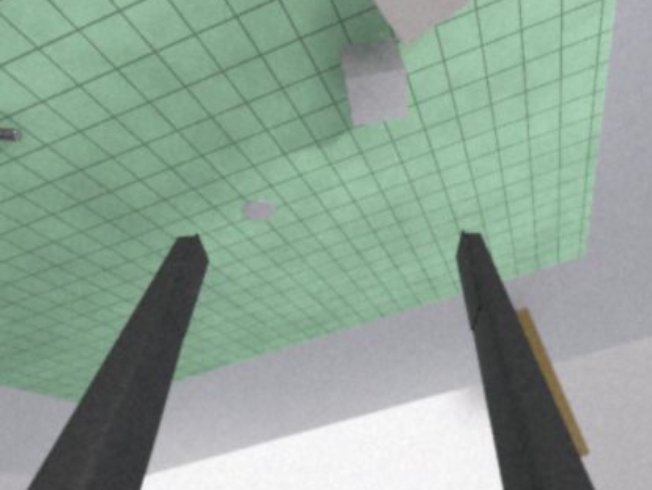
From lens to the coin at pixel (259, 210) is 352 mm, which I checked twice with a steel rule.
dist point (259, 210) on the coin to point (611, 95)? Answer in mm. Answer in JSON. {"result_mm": 1584}
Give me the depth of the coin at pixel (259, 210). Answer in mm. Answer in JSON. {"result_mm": 352}
